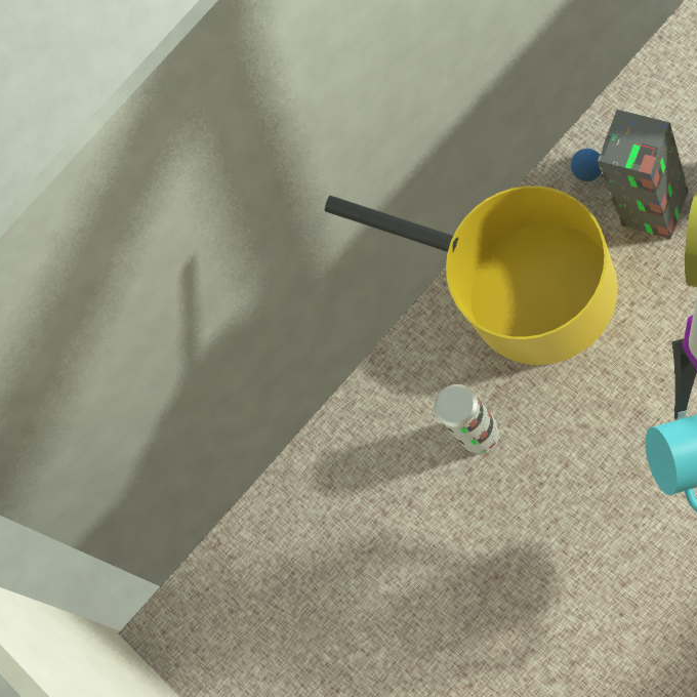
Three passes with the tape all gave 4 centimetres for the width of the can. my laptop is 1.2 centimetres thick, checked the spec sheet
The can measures 4 centimetres across.
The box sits 158 centimetres from the camera.
